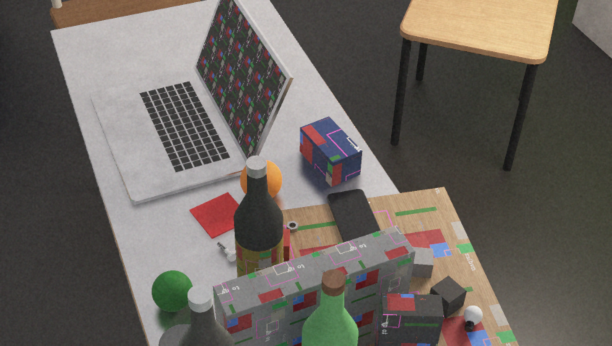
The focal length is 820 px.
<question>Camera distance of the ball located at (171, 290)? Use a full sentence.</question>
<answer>The camera is separated from the ball located at (171, 290) by 131 cm.</answer>
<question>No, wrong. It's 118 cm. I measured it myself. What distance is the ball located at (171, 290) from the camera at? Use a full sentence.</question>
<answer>The camera sees the ball located at (171, 290) at a depth of 118 cm.</answer>
